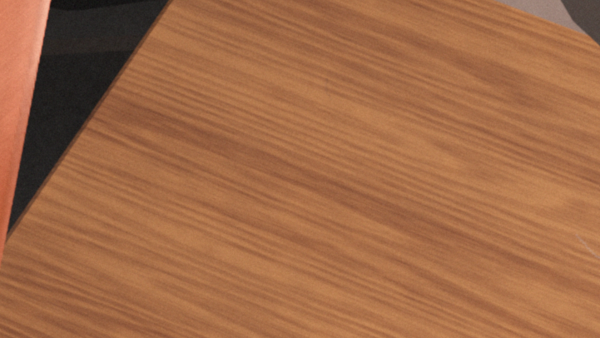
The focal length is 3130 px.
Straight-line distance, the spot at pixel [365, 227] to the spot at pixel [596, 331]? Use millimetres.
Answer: 73
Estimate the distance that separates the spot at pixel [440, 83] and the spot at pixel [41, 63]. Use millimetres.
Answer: 1152
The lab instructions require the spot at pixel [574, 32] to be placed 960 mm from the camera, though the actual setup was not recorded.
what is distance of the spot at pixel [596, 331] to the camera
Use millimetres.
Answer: 873
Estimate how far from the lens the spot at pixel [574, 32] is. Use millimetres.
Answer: 941
